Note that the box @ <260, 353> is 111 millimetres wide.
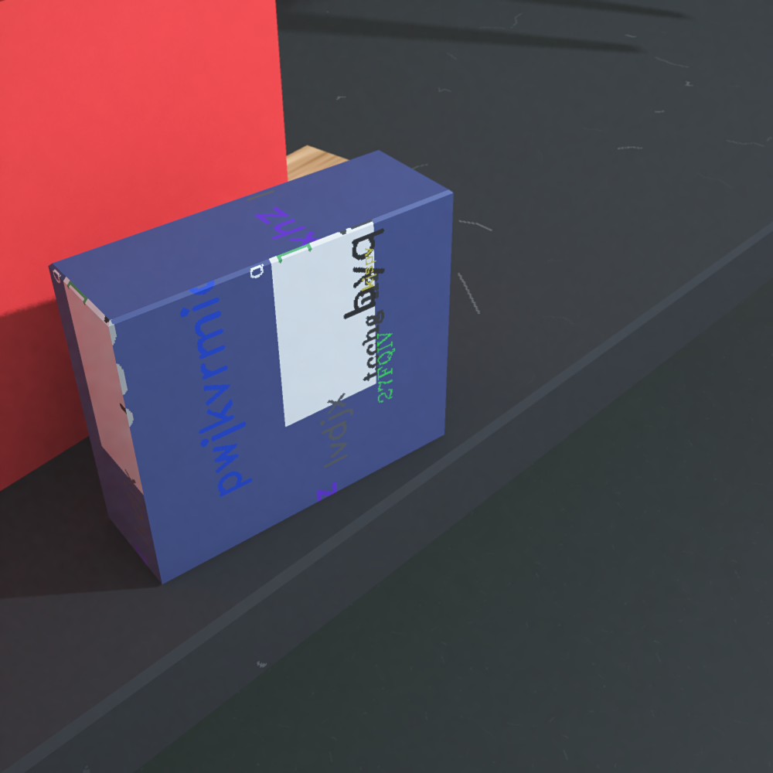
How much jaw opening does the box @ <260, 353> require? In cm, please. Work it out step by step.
Actual size = 11.1 cm (your figure)
Answer: 11.1 cm
